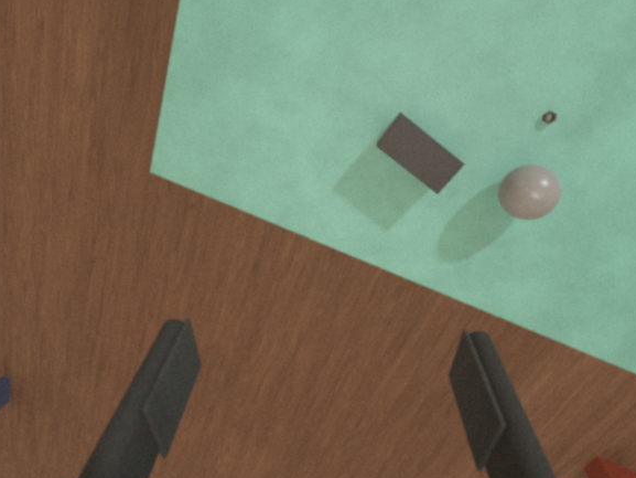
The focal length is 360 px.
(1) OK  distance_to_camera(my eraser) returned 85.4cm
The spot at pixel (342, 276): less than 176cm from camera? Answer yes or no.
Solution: yes
